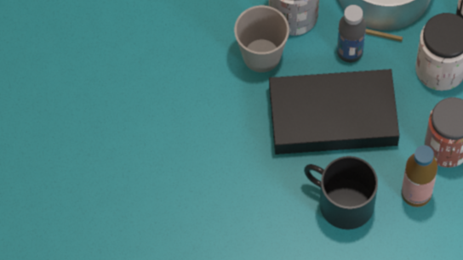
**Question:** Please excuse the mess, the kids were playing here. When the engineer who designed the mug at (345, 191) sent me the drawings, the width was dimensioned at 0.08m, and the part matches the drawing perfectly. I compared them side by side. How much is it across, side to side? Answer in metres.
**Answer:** 0.08

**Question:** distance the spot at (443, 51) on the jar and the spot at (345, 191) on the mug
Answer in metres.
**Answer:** 0.22

